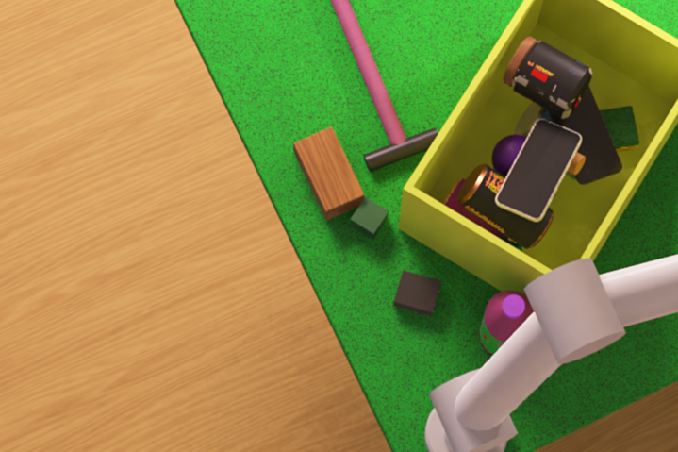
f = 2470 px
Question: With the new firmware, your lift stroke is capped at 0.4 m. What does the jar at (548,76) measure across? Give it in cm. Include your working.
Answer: Depth: about 337.1 cm
Edge pixels: (513, 57), (582, 96)
Apparent size = sqrt((582 - 513)^2 + (96 - 57)^2) = 79 px
True size = depth * apparent size / focal length = 337.1 * 79 / 2470 = 10.8 cm
